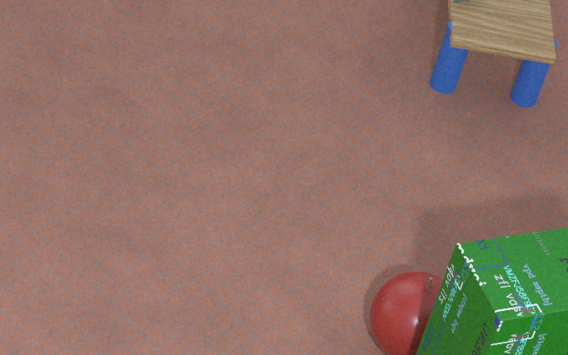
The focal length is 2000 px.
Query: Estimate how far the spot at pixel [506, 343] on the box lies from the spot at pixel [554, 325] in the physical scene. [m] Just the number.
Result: 0.031
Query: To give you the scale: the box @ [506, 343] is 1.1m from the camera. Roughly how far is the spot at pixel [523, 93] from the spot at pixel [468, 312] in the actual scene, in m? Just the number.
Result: 0.368
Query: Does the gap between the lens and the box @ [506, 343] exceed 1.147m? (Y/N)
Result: N
